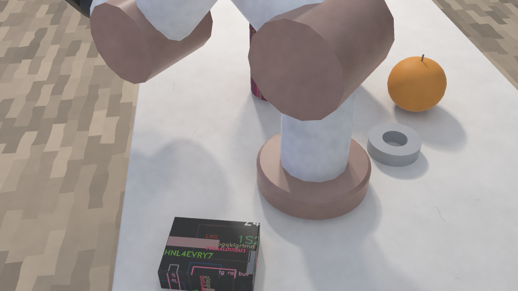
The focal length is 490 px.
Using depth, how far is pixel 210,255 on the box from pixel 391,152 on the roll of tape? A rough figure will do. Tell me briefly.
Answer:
Pixel 210,255 on the box and pixel 391,152 on the roll of tape are 27 cm apart.
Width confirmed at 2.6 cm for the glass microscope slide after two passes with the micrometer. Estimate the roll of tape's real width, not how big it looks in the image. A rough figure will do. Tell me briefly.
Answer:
The true width of the roll of tape is 6 cm.
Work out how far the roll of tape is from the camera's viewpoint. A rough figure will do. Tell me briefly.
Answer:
Seen from the camera, the roll of tape lies at a depth of 60 cm.
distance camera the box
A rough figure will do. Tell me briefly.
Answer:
Relative to the camera, the box sits at a depth of 48 cm.
